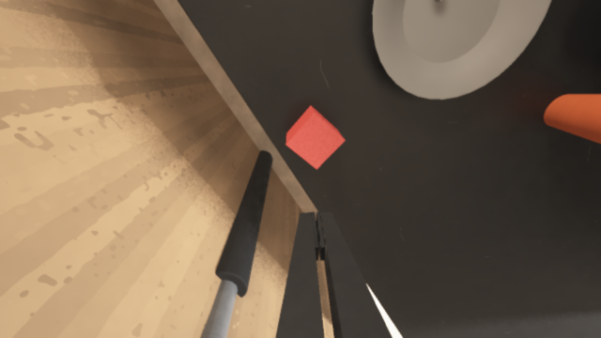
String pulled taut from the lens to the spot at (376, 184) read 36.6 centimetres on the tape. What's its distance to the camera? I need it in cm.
36.6 centimetres.
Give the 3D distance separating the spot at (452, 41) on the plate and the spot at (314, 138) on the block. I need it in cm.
21.6 centimetres.
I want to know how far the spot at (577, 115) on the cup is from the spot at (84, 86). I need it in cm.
72.7 centimetres.
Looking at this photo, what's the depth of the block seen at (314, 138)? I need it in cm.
27.2 centimetres.
